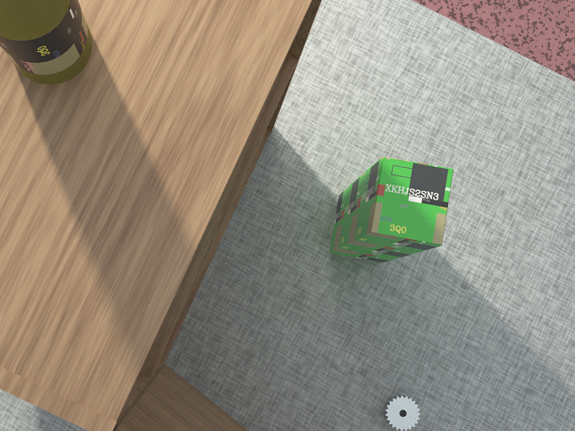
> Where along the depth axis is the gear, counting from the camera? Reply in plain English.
Approximately 78.5cm.
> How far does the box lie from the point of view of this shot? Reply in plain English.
About 61.6cm from the camera.
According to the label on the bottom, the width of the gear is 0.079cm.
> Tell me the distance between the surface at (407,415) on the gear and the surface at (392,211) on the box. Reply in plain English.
My estimate is 29cm.
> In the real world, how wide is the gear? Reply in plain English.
That 0.079cm doesn't fit this picture. I'd estimate 4.1cm.
